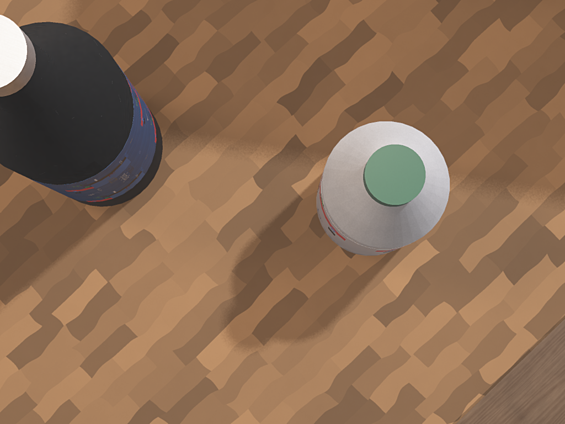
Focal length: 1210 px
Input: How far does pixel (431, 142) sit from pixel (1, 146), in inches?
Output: Around 8.9 inches
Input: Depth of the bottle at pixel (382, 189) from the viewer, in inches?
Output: Around 23.4 inches
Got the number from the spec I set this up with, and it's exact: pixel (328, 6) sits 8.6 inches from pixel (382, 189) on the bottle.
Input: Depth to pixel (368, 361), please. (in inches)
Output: Around 29.9 inches
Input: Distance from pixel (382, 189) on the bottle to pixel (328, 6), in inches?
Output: 8.6 inches
